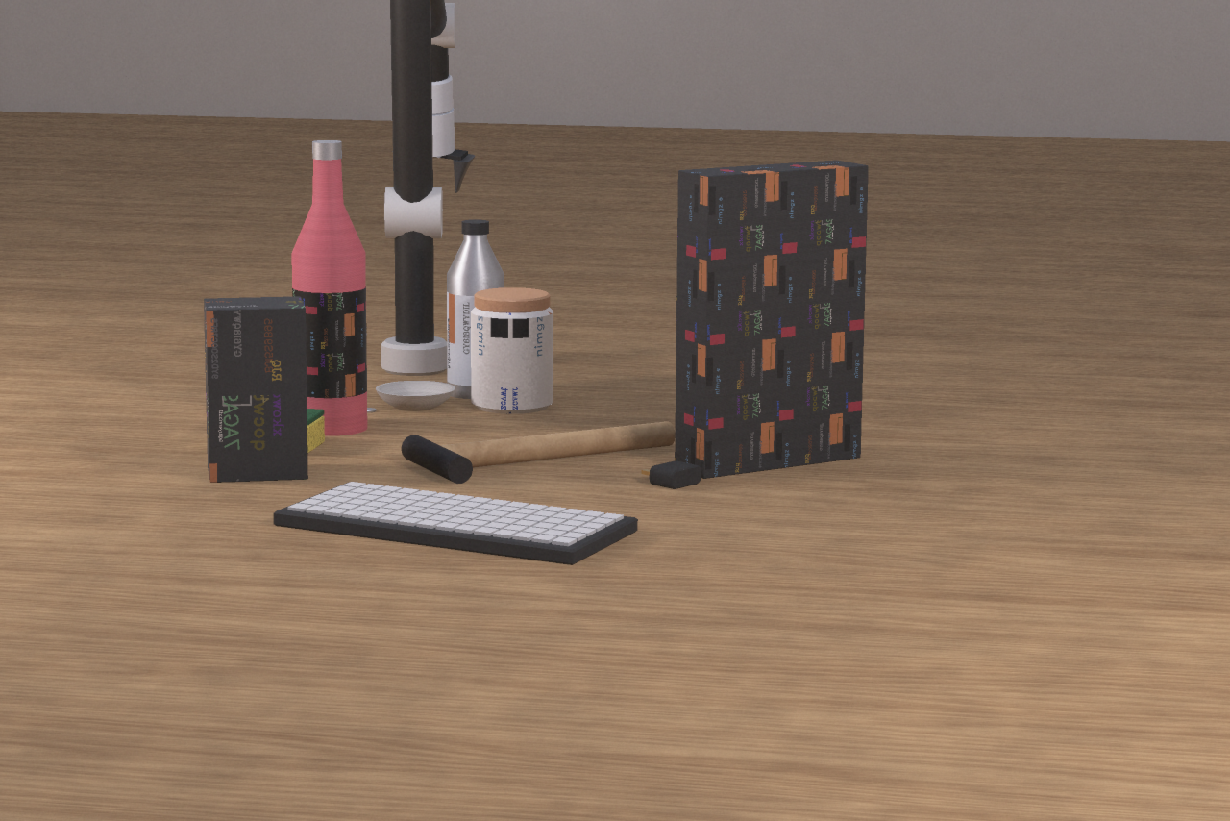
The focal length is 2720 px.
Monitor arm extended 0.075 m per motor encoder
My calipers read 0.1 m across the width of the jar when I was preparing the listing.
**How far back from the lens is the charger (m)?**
3 m

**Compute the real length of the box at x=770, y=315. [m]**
0.3 m

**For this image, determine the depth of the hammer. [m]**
3.1 m

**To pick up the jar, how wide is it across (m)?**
0.1 m

